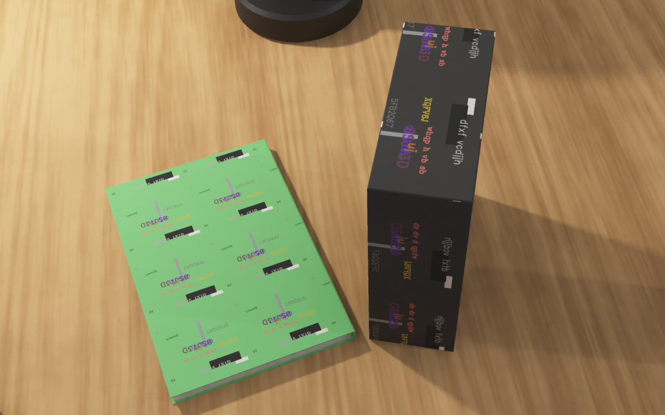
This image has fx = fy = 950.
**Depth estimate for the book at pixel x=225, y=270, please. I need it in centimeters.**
approx. 75.9 cm

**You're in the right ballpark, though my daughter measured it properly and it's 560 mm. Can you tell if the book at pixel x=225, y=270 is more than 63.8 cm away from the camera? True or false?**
false

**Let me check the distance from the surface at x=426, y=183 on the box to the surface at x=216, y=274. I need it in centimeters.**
approx. 17.8 cm

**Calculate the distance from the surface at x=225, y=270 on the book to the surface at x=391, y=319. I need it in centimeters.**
approx. 10.8 cm

